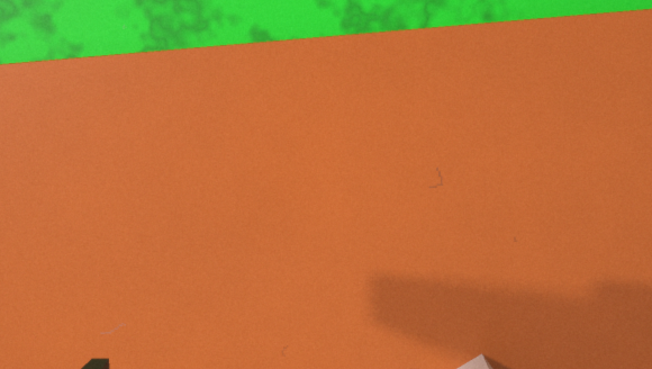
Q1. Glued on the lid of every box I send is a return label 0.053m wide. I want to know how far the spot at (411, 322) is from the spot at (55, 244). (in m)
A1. 0.113m

